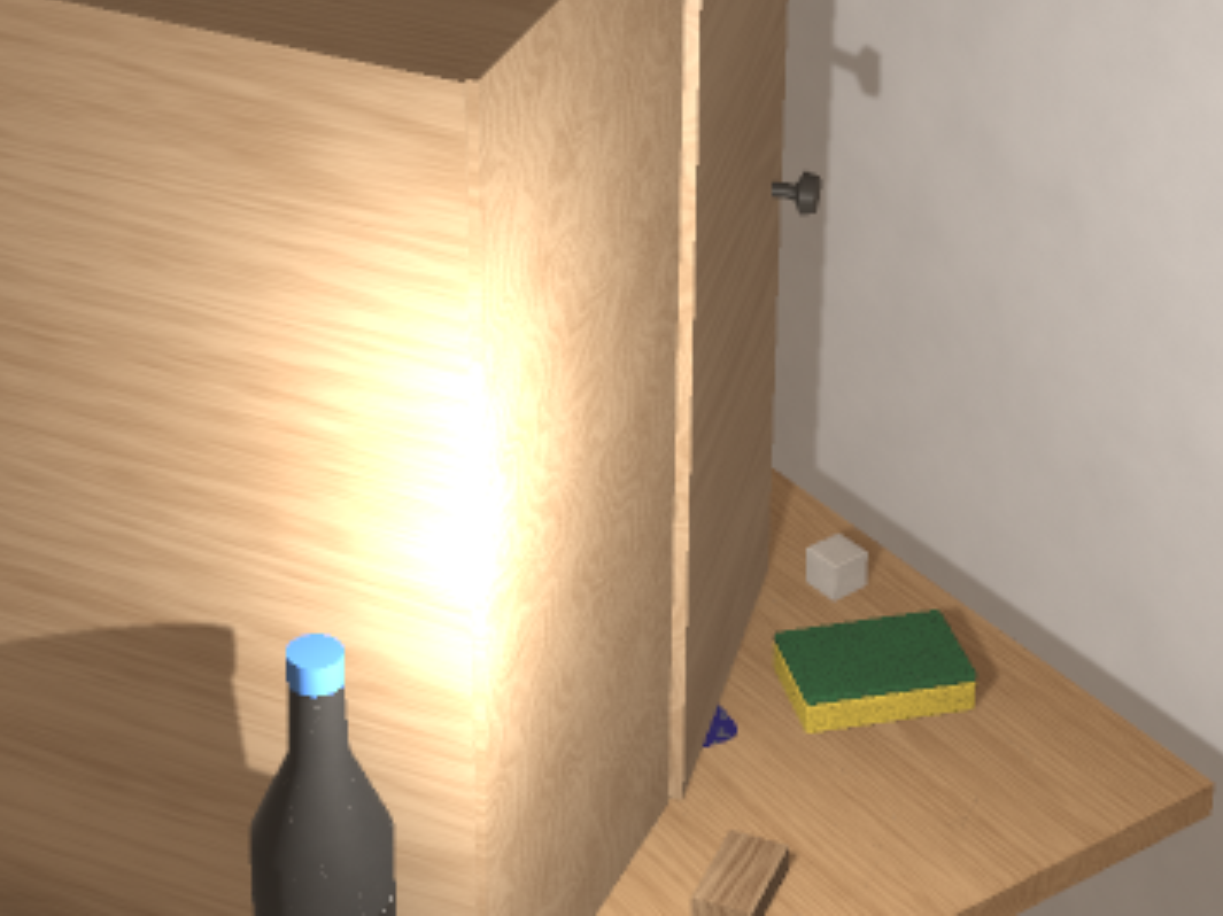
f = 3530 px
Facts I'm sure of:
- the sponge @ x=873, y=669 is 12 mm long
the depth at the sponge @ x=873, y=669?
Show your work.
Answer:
12 mm can't be right, so I'll go by the picture.
Real span ≈ 12.0 cm
Endpoints: (782, 684), (967, 657)
Apparent span = √((967 - 782)² + (684 - 657)²) = 187 px
Distance from the camera = focal length × real span / apparent span = 3530 × 12.0 / 187 = 226.5 cm
